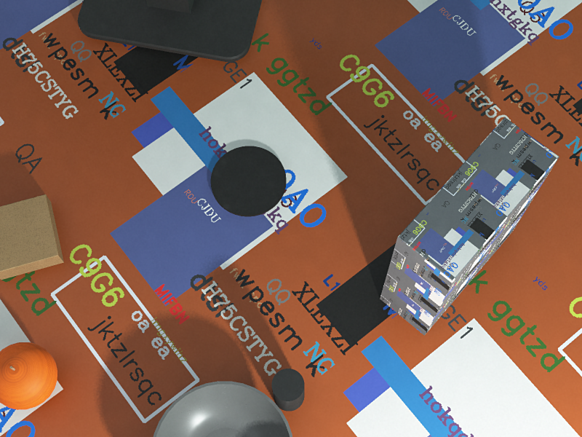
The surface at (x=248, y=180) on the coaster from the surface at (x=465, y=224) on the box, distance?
31.7 centimetres
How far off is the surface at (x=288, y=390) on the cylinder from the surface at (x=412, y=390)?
14.6 centimetres
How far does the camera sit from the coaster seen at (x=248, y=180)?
105.3 centimetres
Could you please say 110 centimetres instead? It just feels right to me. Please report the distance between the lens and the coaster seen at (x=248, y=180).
105.3 centimetres
